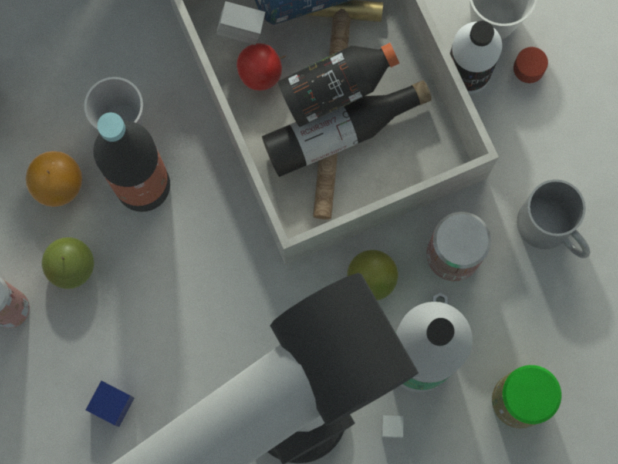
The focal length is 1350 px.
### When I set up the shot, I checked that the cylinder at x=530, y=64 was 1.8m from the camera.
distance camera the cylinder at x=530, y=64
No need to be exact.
1.8m.

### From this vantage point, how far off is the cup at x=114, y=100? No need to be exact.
1.8m.

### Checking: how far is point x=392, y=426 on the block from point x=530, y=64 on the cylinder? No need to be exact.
0.5m.

